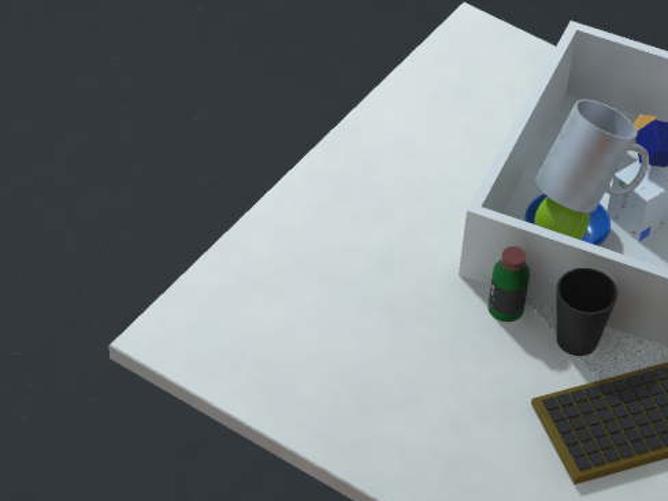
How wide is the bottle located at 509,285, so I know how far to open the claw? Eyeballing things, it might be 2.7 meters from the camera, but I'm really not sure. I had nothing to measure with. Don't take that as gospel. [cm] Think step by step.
Depth ≈ 252.1 cm
Endpoints: (491, 281), (527, 287)
Size in the image = sqrt((527 - 491)^2 + (287 - 281)^2) = 36 px
Focal length ≈ 2020 px
Actual size = depth * size in the image / focal length = 252.1 * 36 / 2020 = 4.5 cm
